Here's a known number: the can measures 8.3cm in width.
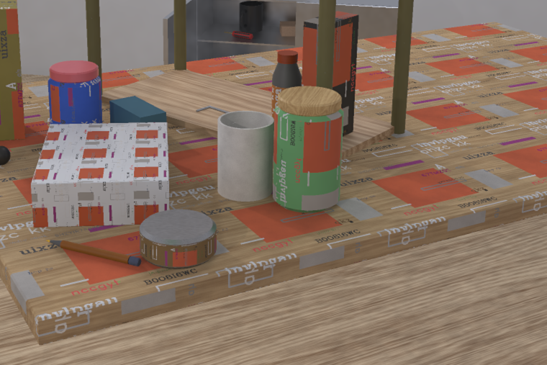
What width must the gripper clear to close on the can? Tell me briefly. 8.3cm
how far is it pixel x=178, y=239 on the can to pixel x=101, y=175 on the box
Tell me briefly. Straight line: 16cm.
